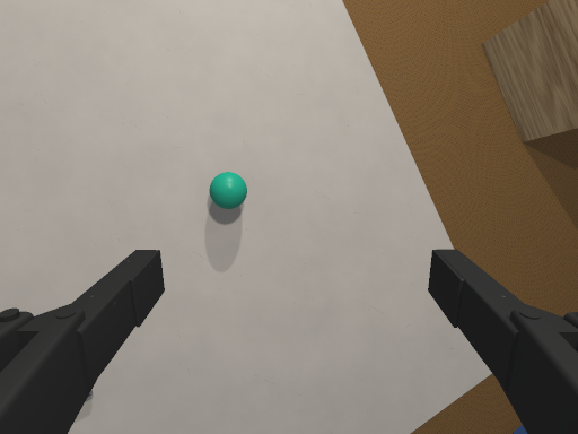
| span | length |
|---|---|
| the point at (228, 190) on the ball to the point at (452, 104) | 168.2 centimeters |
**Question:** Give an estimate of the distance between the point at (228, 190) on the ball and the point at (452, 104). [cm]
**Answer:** 168.2 centimeters

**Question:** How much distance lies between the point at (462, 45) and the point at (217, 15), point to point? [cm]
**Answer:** 171.5 centimeters

